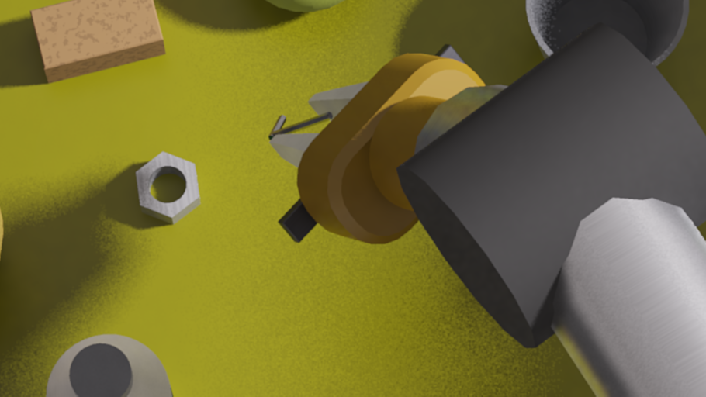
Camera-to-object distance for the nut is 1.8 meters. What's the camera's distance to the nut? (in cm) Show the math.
Distance from the camera = 180.0 cm (as stated)
There's nothing to calculate: the depth is 180.0 cm.
